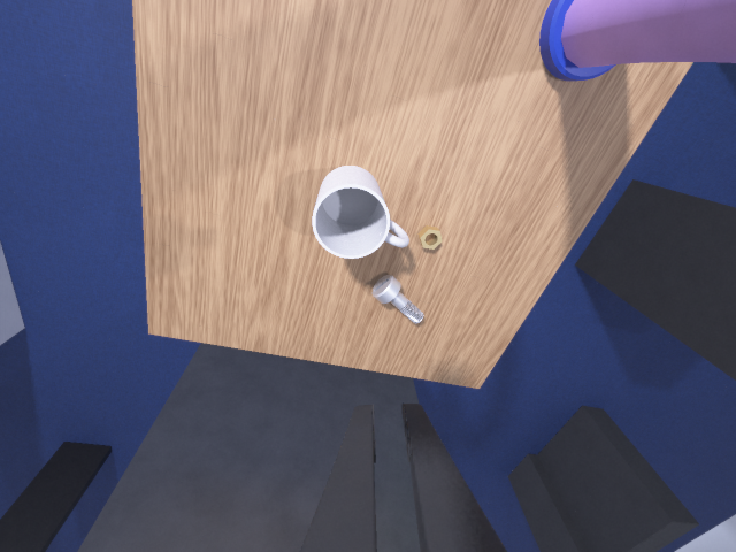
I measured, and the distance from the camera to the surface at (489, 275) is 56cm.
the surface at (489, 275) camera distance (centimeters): 56
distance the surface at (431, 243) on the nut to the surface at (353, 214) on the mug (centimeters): 13.6
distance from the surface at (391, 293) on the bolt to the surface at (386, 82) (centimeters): 30
